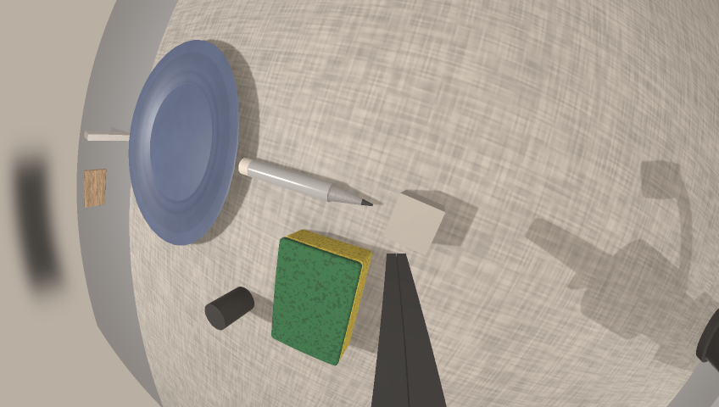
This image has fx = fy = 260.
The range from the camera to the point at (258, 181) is 250 mm.
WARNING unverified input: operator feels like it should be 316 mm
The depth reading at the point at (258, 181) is 250 mm.
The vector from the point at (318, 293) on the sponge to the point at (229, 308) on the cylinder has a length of 113 mm.
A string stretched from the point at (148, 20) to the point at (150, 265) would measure 2677 mm.
